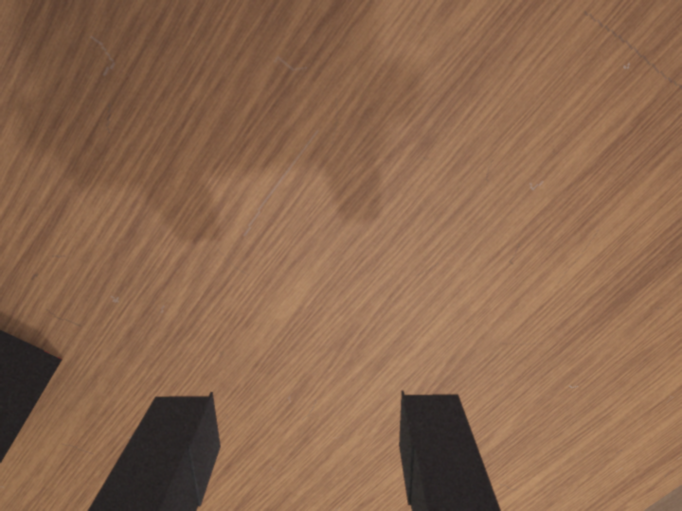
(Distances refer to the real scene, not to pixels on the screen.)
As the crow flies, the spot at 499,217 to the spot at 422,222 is 0.03 meters.
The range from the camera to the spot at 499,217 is 0.19 meters.
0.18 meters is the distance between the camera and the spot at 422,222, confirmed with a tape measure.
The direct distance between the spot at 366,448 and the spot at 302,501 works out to 0.05 meters.
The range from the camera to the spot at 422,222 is 0.18 meters.
